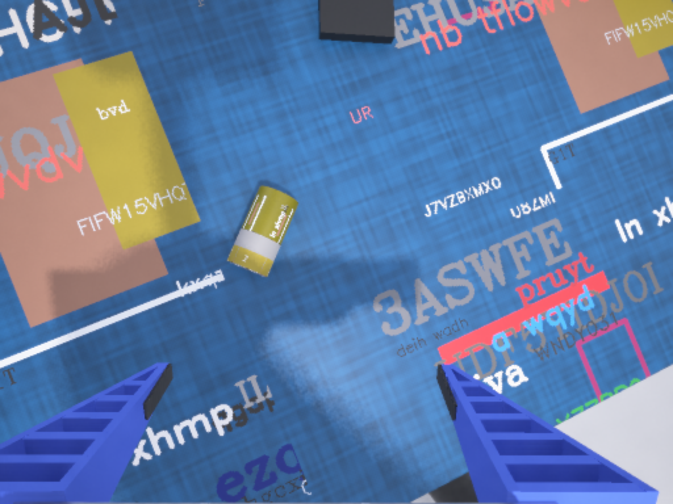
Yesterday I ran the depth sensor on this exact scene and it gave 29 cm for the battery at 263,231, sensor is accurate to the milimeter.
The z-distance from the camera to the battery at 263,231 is 29 cm.
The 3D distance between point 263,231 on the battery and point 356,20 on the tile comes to 17 cm.
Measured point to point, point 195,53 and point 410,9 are 17 cm apart.
